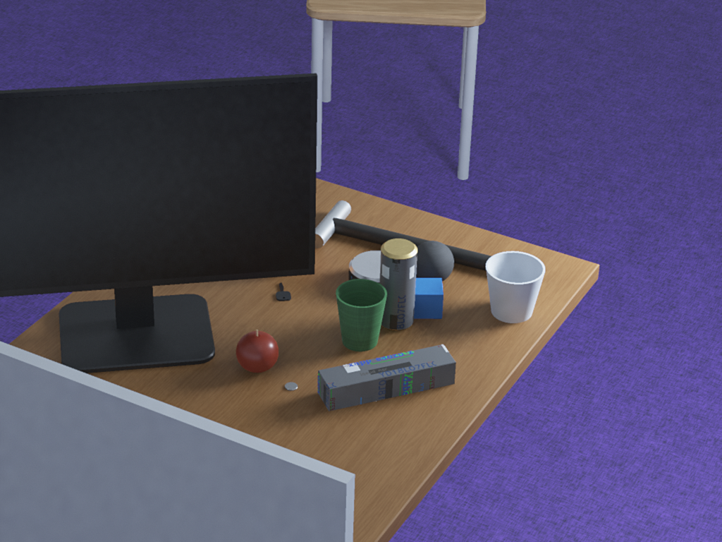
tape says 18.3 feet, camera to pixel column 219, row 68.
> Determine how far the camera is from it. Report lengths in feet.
18.3
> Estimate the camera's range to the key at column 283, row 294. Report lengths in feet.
9.8
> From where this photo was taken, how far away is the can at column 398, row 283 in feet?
9.4
